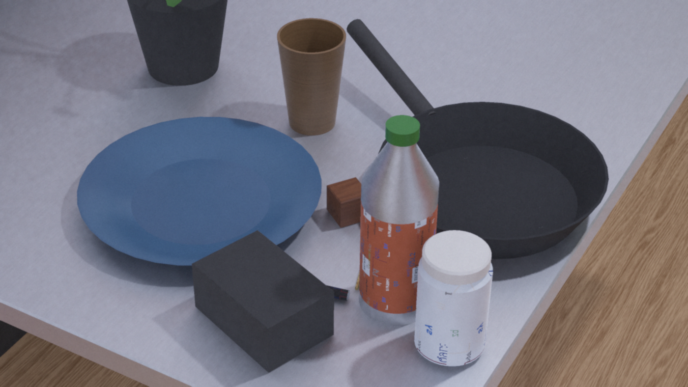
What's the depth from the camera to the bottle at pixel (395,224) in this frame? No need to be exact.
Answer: Roughly 117 centimeters.
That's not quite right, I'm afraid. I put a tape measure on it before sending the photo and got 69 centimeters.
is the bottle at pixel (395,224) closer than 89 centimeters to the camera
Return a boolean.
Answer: True
